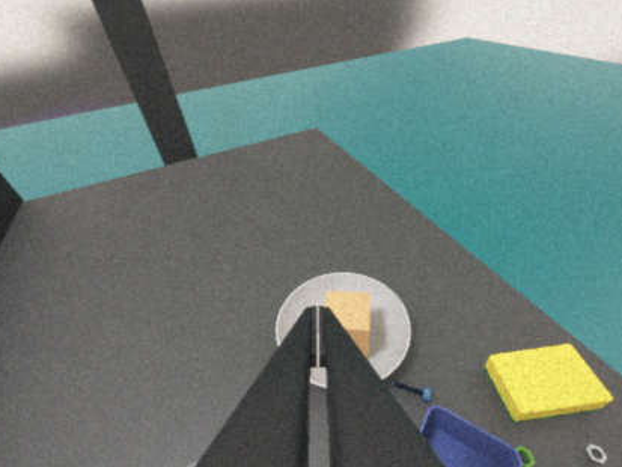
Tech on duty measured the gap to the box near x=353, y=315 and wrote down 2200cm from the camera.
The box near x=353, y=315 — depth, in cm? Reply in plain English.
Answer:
About 40.7cm, going by the photo. Is 2200cm a typo?
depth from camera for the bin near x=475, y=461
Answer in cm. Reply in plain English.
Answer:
Its depth is about 33.9cm.
